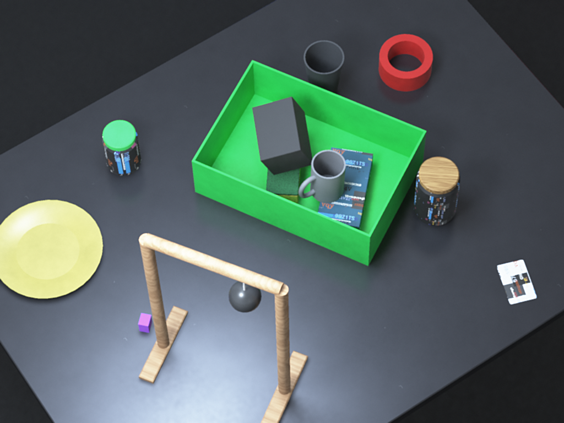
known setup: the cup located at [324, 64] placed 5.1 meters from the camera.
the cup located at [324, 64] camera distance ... 5.1 meters
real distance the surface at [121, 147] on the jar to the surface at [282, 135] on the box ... 0.44 meters
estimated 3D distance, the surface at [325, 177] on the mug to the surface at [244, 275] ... 0.69 meters
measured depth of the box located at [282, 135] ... 4.82 meters
